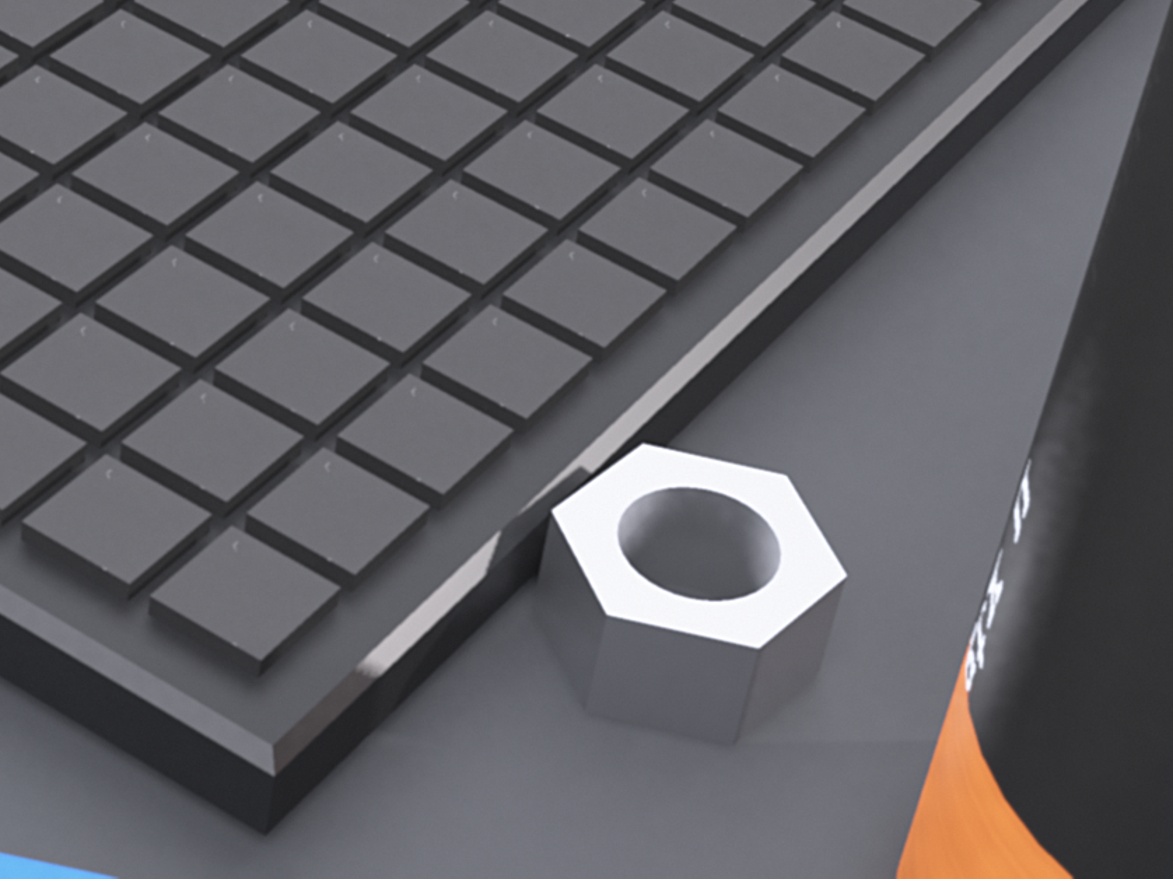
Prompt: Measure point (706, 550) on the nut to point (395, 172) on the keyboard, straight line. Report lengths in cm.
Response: approximately 7.3 cm

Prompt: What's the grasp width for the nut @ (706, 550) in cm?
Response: approximately 3.7 cm

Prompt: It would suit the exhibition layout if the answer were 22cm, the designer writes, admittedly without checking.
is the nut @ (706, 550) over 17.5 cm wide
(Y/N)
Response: N

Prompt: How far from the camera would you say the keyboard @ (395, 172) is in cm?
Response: approximately 48.3 cm

